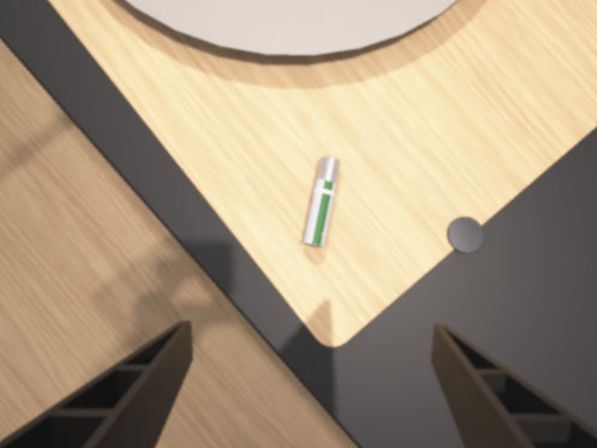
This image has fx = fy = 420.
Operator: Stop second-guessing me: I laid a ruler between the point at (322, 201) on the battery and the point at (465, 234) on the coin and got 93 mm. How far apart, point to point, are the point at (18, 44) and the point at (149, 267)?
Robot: 1181 mm
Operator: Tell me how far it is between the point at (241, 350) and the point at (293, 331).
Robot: 1170 mm
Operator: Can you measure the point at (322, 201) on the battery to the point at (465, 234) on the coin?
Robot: 93 mm
